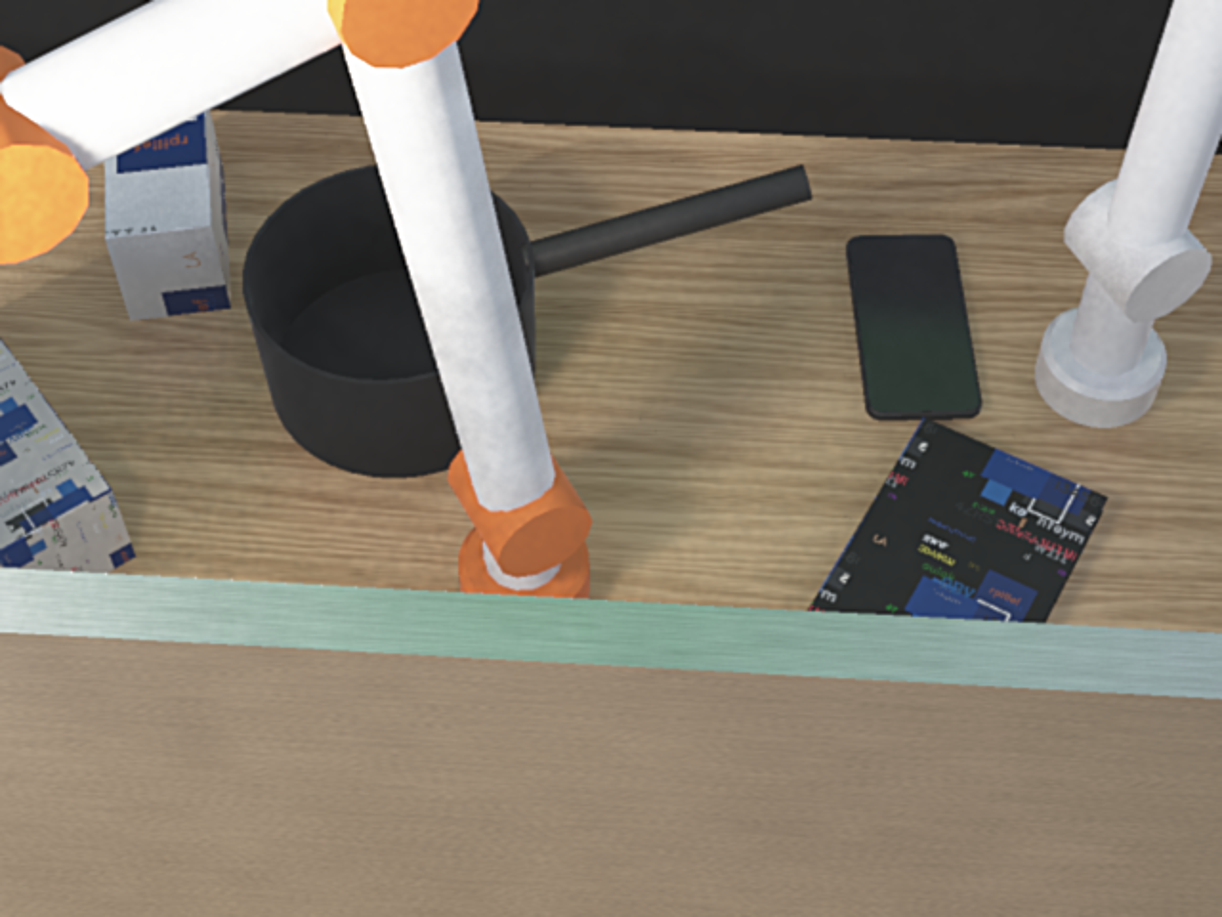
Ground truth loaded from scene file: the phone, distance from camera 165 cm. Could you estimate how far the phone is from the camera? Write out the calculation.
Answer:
Distance: about 165.0 cm (given)
Answer: 165.0 cm
